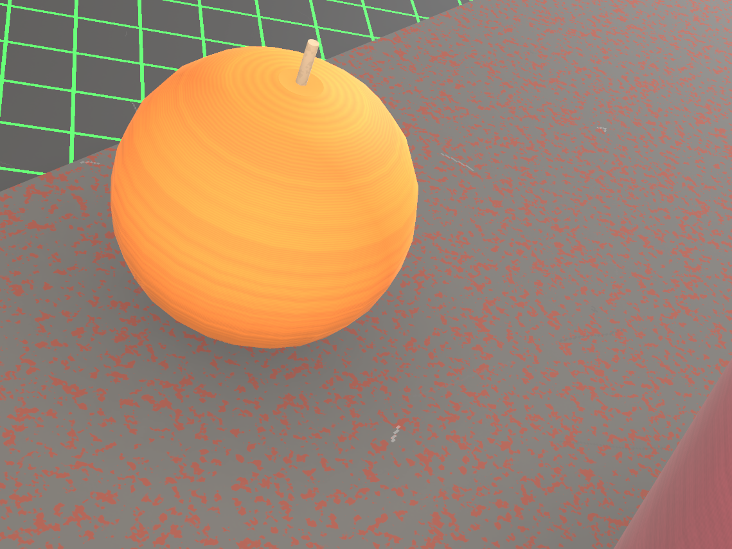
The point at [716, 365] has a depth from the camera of 14.1 inches.
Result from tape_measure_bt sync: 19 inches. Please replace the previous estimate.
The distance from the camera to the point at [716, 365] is 19 inches.
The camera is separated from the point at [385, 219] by 14.9 inches.
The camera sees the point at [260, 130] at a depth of 14.3 inches.
